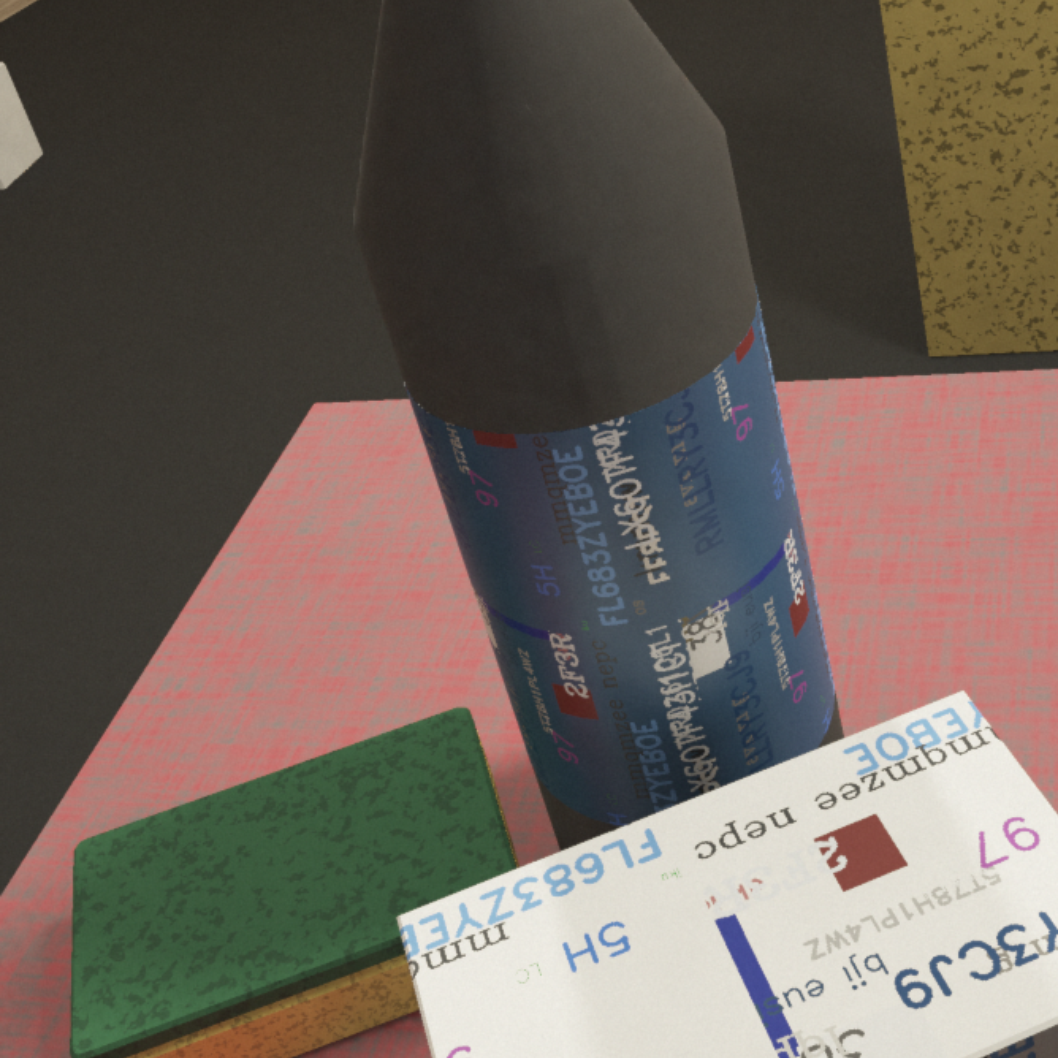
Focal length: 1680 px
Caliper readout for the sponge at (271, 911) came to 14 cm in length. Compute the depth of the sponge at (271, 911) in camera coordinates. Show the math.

Real span: about 14.0 cm (from the question)
Opposite edges: (72, 990), (508, 836)
Apparent span = sqrt((508 - 72)^2 + (990 - 836)^2) = 462 px
Distance from the camera = focal length * real span / apparent span = 1680 * 14.0 / 462 = 50.9 cm
